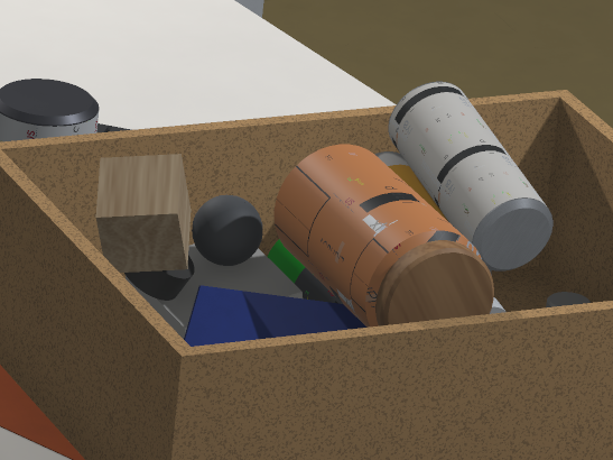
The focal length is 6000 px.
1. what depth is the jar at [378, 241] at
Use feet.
11.4 feet
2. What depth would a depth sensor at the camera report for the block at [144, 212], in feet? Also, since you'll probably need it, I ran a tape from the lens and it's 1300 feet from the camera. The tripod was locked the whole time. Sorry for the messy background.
It looks closer to 11.6 feet, so I'd double-check that 1300 feet.
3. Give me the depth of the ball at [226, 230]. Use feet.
11.8 feet
